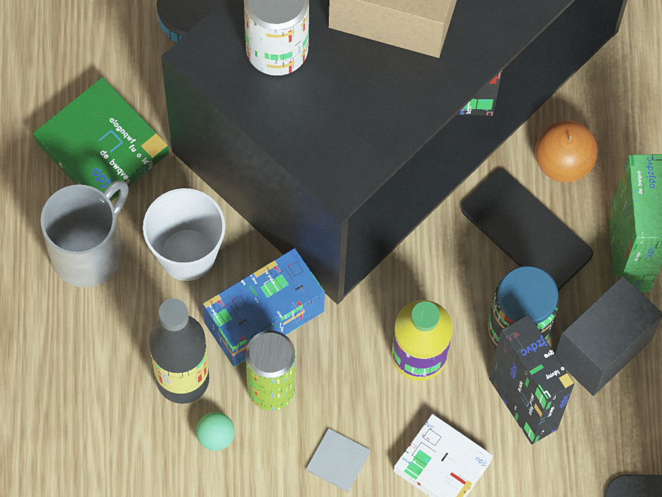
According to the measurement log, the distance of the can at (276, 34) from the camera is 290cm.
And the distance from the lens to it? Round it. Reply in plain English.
The depth of the can at (276, 34) is 290cm.
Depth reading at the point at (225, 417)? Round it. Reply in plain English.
The distance between the lens and the point at (225, 417) is 314cm.
